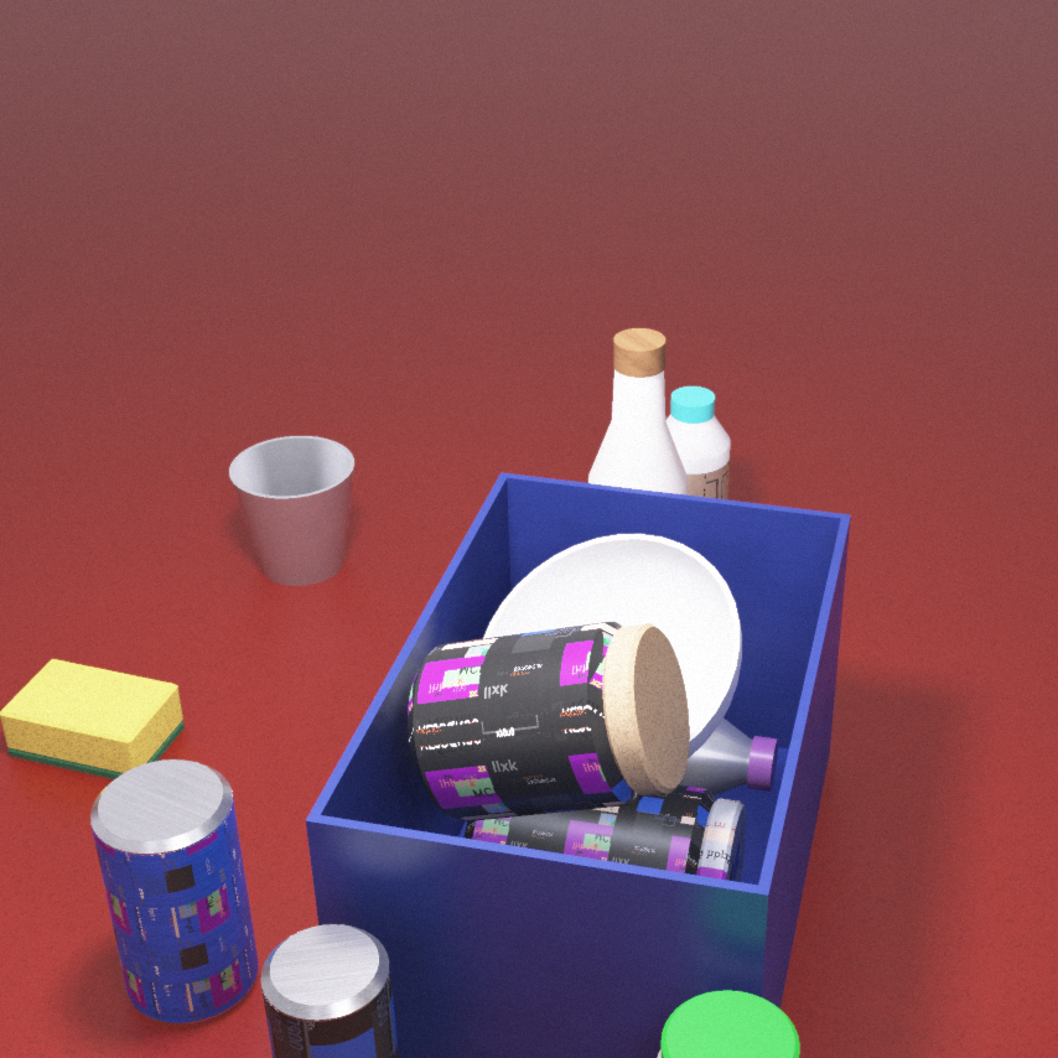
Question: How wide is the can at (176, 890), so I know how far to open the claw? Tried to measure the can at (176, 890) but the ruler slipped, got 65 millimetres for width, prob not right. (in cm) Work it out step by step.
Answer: Depth ≈ 83.0 cm
Opposite edges: (108, 903), (245, 880)
Size in pixels = √((245 − 108)² + (903 − 880)²) = 139 px
Focal length ≈ 1730 px
Real size = depth × size in pixels / focal length = 83.0 × 139 / 1730 = 6.7 cm
